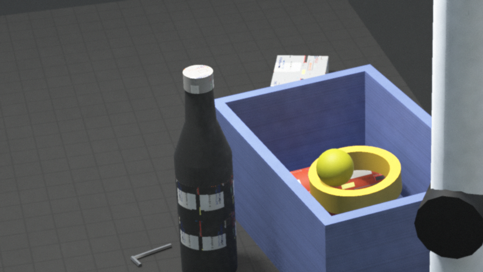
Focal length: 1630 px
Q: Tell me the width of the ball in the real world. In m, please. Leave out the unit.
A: 0.04
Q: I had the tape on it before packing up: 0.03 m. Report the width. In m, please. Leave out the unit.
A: 0.03
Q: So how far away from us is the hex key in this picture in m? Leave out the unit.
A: 1.37
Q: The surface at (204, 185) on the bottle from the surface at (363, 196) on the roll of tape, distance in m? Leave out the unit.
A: 0.13
